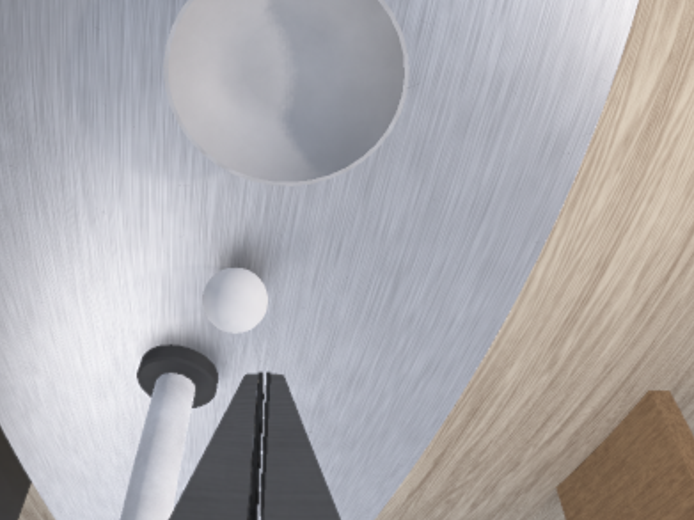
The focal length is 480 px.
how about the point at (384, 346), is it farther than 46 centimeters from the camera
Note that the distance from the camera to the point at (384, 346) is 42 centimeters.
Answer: No.
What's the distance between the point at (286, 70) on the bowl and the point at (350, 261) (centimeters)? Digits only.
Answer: 15
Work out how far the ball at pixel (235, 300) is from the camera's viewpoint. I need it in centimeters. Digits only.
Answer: 32
